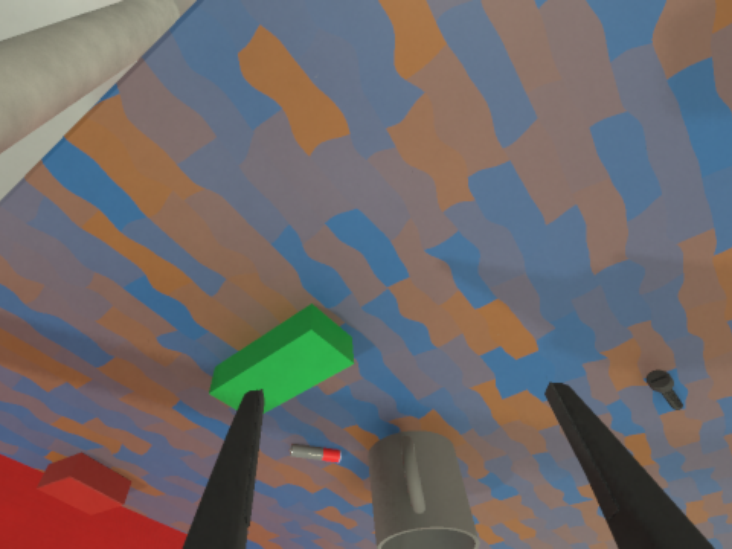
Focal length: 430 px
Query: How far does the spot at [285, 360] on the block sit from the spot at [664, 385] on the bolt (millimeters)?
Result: 269 millimeters
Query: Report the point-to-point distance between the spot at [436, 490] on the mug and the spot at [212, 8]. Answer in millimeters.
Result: 336 millimeters
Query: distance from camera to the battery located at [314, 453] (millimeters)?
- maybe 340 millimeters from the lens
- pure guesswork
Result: 366 millimeters
